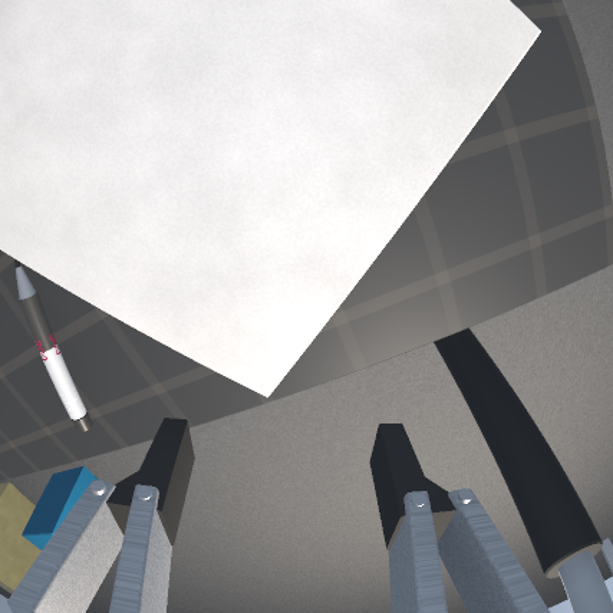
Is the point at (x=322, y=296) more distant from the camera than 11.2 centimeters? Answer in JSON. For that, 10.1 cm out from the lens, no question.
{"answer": false}

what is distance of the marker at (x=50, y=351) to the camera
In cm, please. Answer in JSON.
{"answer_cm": 16.2}

